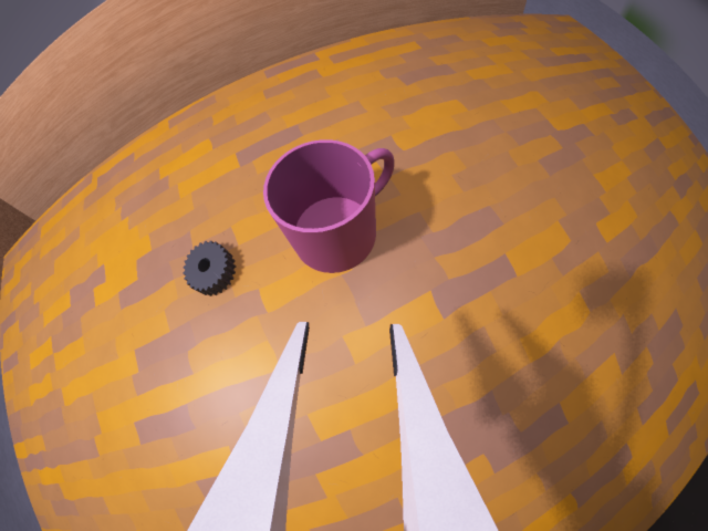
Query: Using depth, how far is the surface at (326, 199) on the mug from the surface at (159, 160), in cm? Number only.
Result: 28.5
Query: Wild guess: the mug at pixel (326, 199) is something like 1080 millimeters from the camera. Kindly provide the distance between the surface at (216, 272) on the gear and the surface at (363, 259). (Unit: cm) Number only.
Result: 15
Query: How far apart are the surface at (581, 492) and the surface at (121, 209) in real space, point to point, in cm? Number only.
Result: 69.2
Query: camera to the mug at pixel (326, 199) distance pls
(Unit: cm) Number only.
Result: 32.9
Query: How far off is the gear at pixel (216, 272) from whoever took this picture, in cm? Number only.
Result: 29.1
